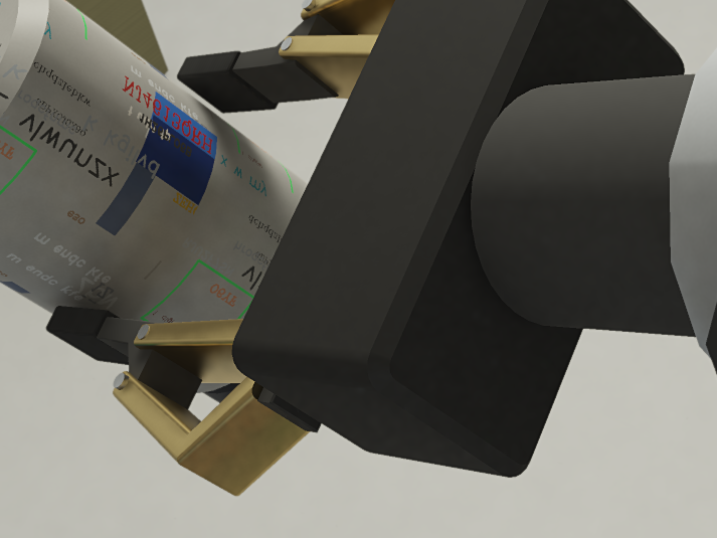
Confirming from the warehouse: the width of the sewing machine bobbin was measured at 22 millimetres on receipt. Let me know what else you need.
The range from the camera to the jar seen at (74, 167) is 466 millimetres.
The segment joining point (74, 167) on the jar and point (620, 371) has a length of 1657 millimetres.
